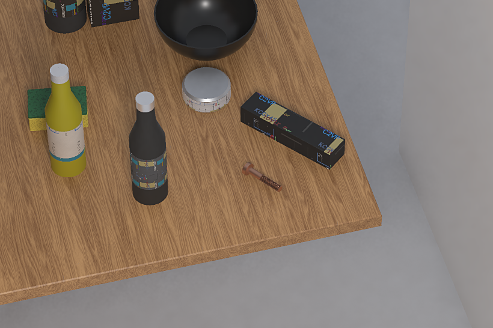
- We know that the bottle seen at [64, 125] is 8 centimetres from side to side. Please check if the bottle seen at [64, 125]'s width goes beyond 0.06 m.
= yes
